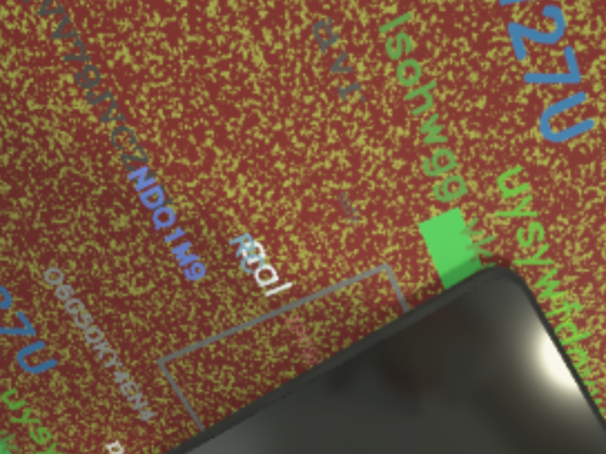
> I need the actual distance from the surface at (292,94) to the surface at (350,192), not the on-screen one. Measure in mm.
around 28 millimeters
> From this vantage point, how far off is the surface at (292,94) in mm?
around 145 millimeters
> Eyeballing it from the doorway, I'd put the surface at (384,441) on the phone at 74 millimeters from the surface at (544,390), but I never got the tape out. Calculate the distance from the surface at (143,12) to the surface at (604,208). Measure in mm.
around 126 millimeters
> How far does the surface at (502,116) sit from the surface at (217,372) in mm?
around 111 millimeters
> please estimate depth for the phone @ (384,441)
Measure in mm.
around 147 millimeters
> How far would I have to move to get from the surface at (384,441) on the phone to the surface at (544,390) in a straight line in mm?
around 50 millimeters
